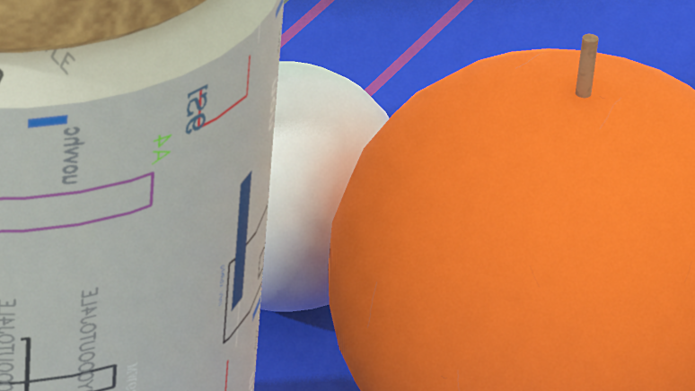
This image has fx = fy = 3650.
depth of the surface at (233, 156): 0.502 metres
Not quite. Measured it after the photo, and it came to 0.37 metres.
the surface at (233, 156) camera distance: 0.37 metres
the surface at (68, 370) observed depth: 0.368 metres
